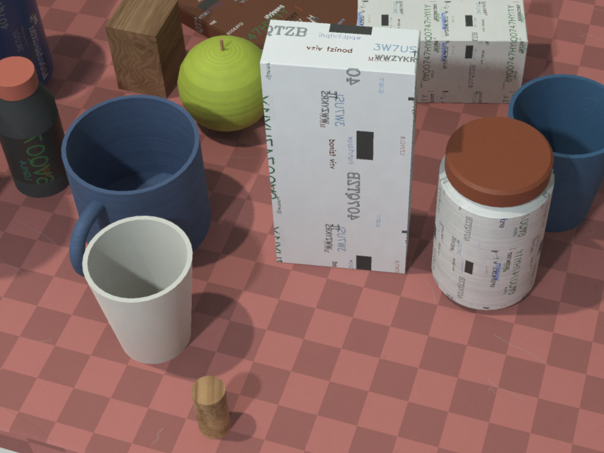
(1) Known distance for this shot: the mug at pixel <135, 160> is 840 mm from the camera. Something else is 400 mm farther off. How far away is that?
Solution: Going by the figure you gave, it's 1240 mm.
